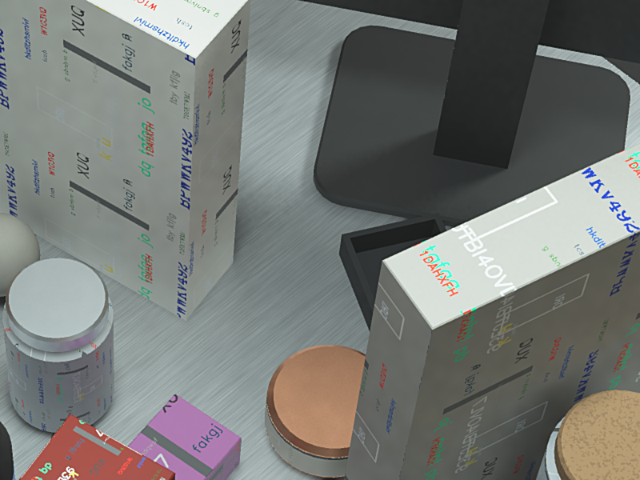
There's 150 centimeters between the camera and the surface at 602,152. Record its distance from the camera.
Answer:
The camera is 150 centimeters from the surface at 602,152.
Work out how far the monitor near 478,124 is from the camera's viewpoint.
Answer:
That's 144.9 centimeters.
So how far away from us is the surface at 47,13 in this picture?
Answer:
It's 122.3 centimeters away.
